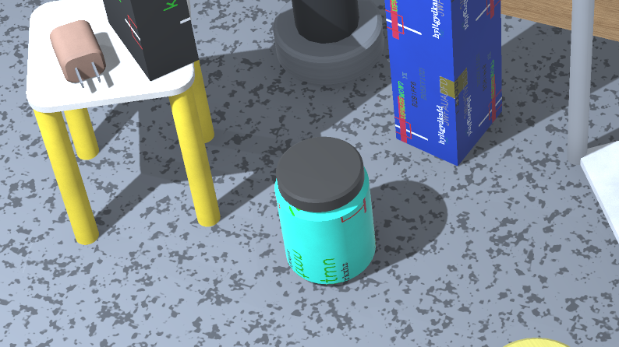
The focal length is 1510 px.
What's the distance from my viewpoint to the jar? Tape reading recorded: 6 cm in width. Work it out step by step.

True span: about 6.0 cm, as given
Edges: (279, 215), (371, 205)
Span in the image = sqrt((371 - 279)^2 + (215 - 205)^2) = 93 px
Depth = focal length * true span / span in the image = 1510 * 6.0 / 93 = 97.4 cm
